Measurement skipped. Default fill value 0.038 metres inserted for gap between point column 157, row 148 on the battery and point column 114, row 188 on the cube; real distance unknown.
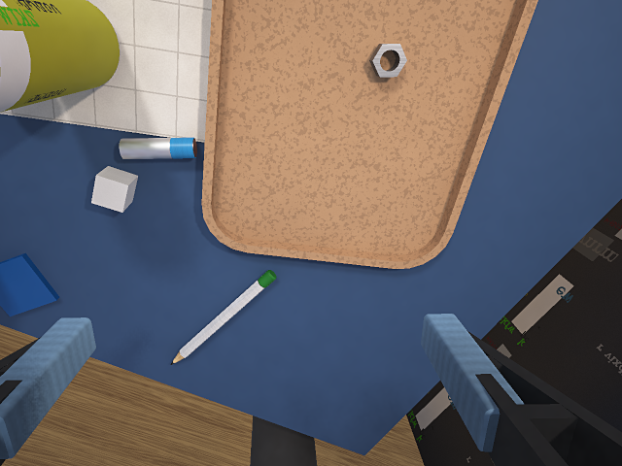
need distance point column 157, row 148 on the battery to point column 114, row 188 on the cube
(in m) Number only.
0.042
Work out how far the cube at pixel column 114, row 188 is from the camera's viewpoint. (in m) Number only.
0.263
